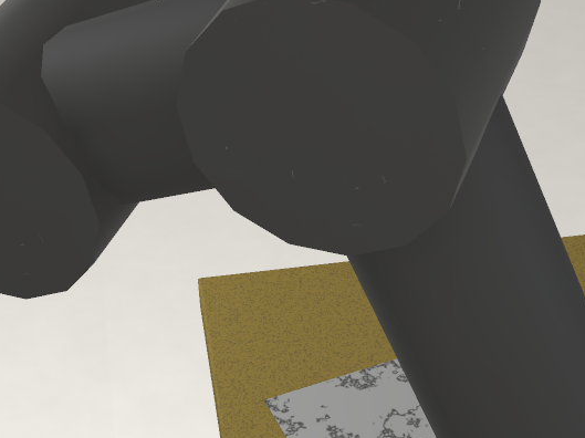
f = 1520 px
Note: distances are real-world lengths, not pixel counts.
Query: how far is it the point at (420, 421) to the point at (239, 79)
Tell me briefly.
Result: 20.3 inches or so.
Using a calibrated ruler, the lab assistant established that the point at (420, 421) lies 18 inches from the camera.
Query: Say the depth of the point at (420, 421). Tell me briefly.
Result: That's given as 18 inches.
